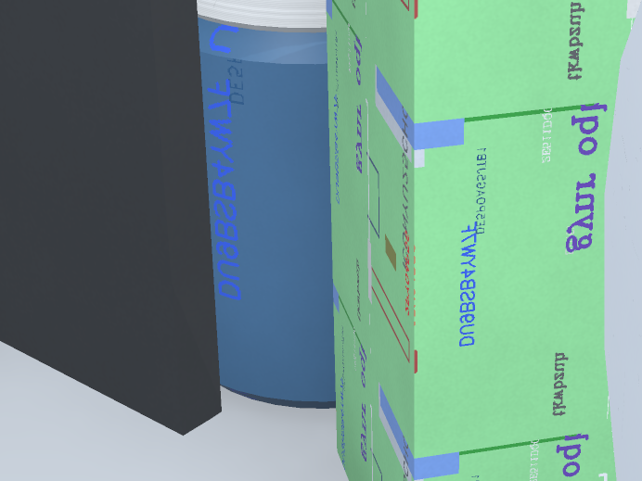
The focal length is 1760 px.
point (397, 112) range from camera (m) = 0.306
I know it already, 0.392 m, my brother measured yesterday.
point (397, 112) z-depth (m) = 0.392
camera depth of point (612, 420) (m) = 0.327
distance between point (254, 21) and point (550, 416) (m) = 0.141
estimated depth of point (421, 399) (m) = 0.412
